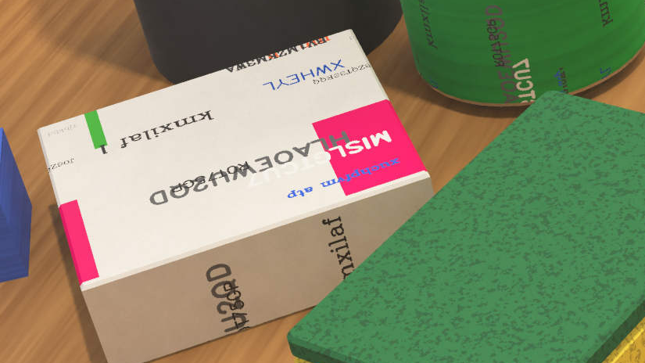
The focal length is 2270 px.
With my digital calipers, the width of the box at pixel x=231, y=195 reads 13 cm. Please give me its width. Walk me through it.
Physical size ≈ 13.0 cm (as stated)
There's nothing to calculate: the width is 13.0 cm.
